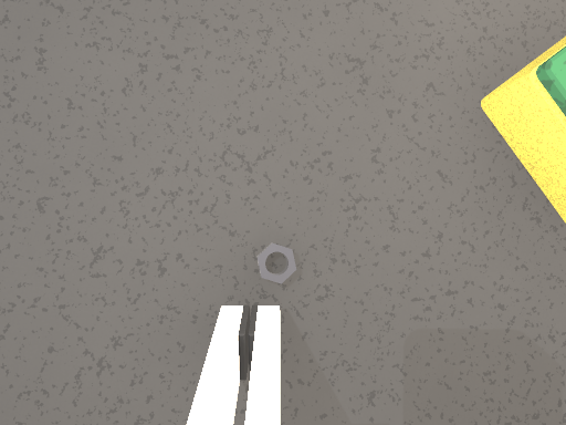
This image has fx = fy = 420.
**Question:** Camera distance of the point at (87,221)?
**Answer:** I'd say 15 cm.

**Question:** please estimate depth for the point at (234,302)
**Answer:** It's about 15 cm away.

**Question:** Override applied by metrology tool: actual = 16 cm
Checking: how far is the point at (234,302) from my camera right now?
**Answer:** I'll go with the given 16 cm.

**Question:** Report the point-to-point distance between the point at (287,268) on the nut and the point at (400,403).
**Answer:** 7 cm

